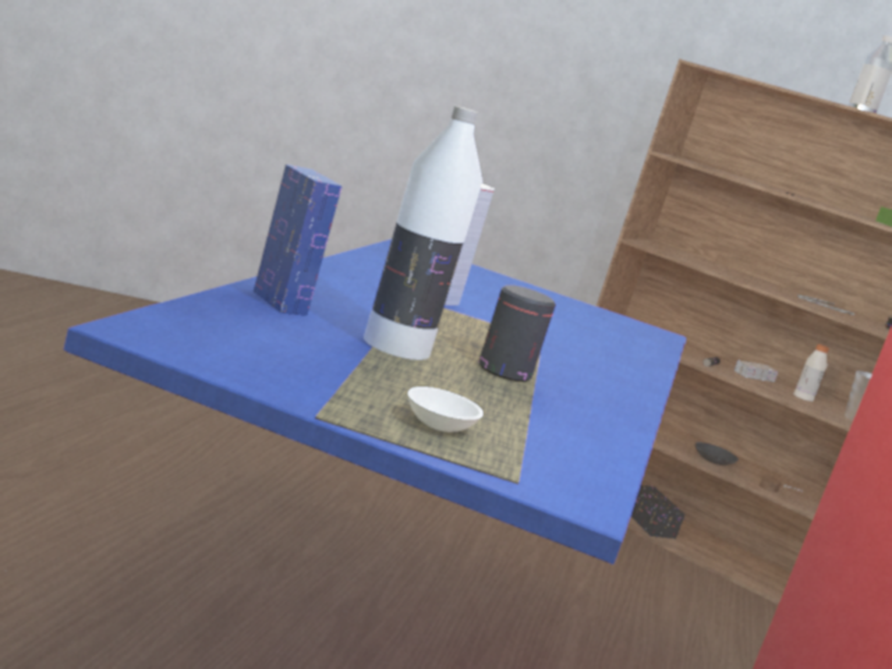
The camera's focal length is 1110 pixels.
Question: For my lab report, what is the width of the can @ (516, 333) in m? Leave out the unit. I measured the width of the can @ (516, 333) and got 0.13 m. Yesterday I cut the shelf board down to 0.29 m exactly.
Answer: 0.13

